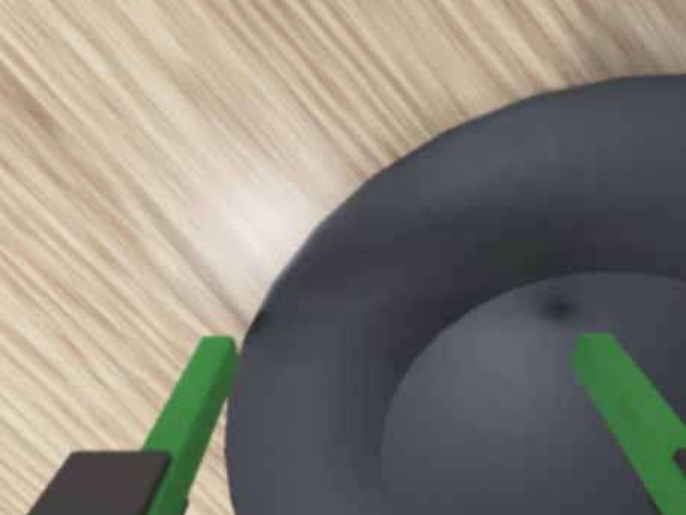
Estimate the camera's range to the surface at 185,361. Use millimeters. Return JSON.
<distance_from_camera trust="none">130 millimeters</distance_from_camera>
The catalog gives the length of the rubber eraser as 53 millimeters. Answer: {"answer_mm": 160}
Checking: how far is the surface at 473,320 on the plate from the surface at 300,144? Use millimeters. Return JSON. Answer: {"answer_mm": 82}
